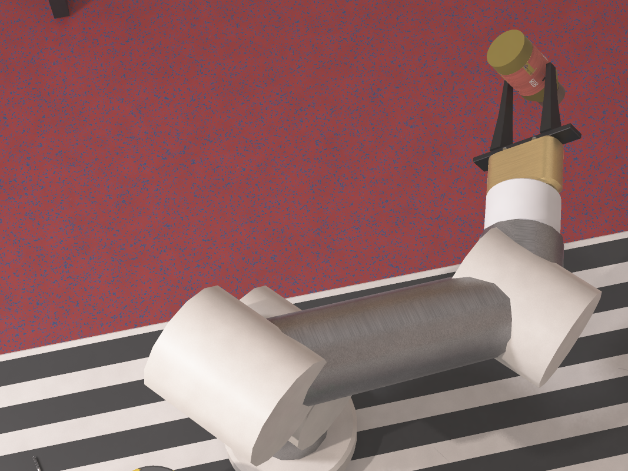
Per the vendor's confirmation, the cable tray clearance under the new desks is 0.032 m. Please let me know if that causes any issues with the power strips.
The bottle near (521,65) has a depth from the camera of 1.266 m.
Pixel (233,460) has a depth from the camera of 1.252 m.
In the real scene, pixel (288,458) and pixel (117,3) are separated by 1.62 m, point to point.
